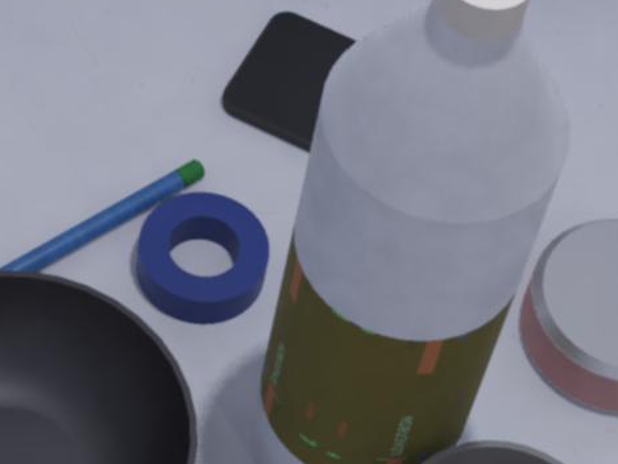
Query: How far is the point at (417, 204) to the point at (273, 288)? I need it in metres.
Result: Looks like 0.263 m.
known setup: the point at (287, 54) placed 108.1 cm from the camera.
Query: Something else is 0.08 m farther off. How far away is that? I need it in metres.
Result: It works out to 1.161 m.
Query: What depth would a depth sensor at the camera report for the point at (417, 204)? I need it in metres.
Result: Depth: 0.76 m.
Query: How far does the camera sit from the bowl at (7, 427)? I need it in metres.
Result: 0.955 m.
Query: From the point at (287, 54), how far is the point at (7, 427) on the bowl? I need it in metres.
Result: It comes to 0.241 m.
